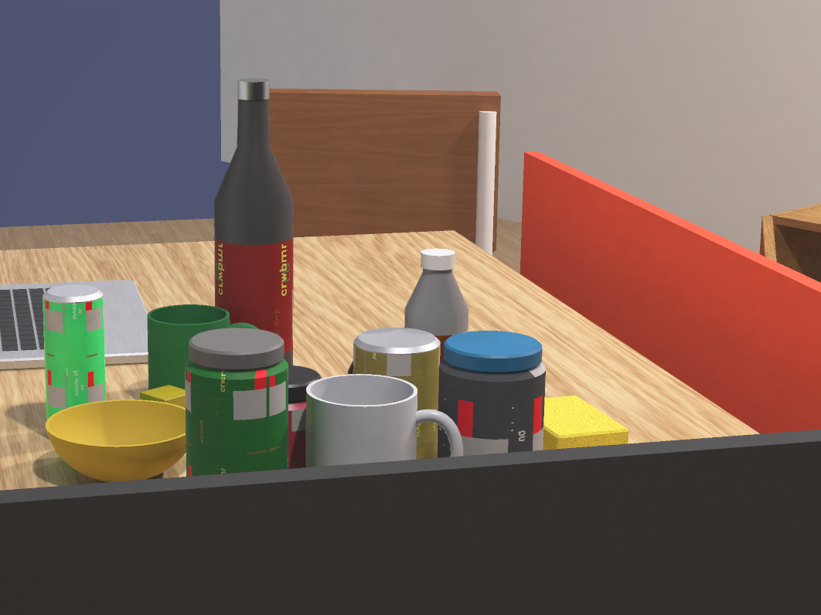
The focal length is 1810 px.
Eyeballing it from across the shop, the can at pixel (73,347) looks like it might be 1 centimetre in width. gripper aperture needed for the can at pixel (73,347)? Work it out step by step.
Depth: about 159.3 cm
Edge pixels: (44, 353), (103, 351)
Apparent size = sqrt((103 - 44)^2 + (353 - 351)^2) = 59 px
Actual size = depth * apparent size / focal length = 159.3 * 59 / 1810 = 5.2 cm
